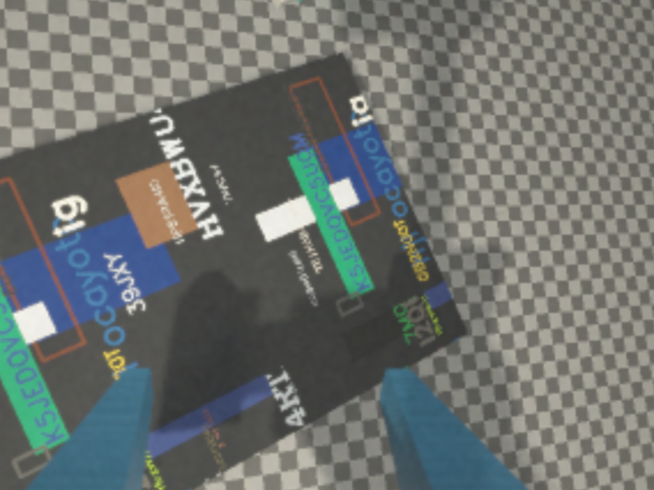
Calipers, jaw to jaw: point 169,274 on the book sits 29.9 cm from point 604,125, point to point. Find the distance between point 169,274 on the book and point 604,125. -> From what you told me, 29.9 cm.
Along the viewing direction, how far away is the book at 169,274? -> Depth: 21.3 cm.
